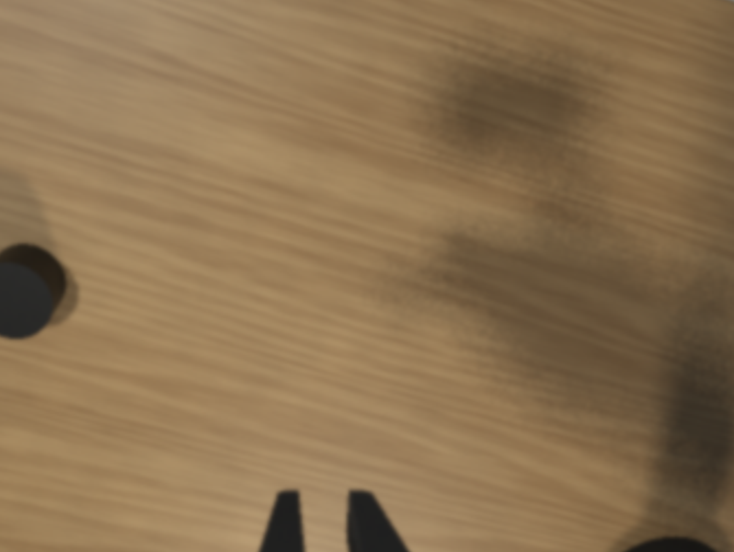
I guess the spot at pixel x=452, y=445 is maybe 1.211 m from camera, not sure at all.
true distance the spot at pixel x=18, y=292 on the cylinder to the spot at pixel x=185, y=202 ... 0.103 m
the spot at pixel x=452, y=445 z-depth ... 0.497 m
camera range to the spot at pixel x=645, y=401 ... 0.505 m
